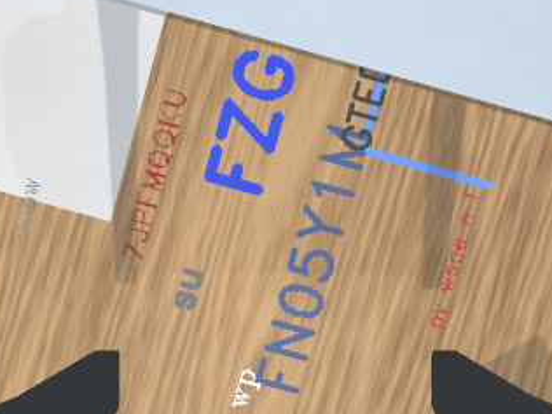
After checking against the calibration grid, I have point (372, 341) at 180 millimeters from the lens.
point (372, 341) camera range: 180 millimeters
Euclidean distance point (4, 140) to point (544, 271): 184 millimeters
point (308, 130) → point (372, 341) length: 74 millimeters
